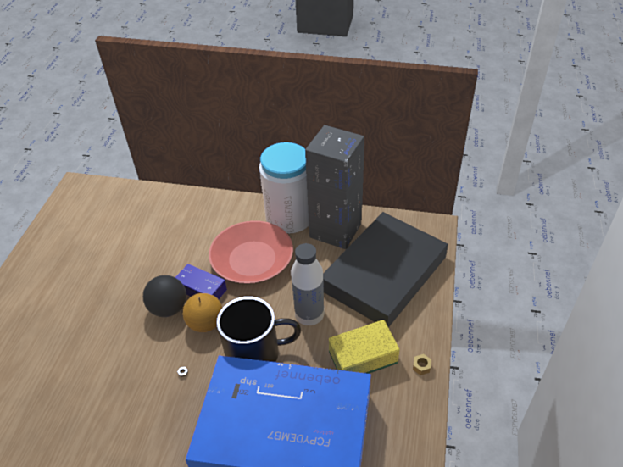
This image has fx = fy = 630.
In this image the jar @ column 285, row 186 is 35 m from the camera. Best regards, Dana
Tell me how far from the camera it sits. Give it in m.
35 m can't be right. It looks like about 1.047 m.
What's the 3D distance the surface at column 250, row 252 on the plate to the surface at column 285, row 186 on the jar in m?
Approx. 0.138 m
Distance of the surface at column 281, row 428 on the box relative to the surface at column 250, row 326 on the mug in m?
Approx. 0.204 m
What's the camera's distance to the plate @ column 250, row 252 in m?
Approx. 1.103 m
